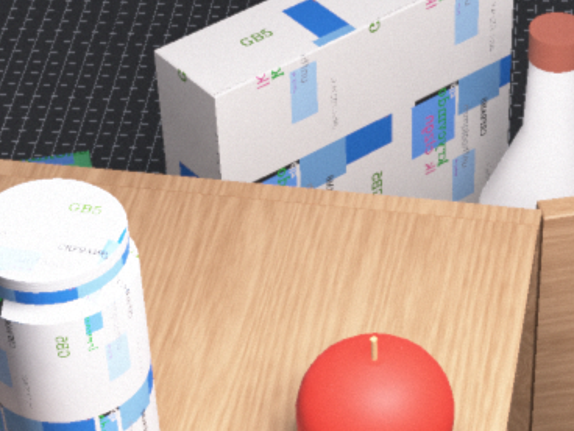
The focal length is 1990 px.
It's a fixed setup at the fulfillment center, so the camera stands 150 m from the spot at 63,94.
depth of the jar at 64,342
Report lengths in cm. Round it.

about 73 cm

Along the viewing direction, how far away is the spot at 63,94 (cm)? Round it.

150 m can't be right. It looks like about 150 cm.

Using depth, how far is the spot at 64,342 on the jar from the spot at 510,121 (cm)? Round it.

about 78 cm

